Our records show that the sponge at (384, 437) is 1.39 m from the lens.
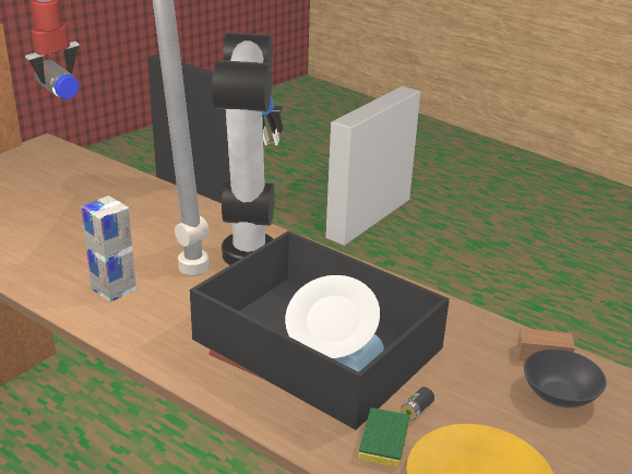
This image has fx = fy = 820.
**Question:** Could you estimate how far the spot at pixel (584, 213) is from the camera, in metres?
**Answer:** 3.81 m.

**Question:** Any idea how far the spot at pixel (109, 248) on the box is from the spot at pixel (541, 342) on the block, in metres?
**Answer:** 0.88 m.

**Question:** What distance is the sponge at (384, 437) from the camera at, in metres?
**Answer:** 1.39 m.

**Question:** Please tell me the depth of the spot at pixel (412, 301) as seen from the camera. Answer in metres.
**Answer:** 1.64 m.

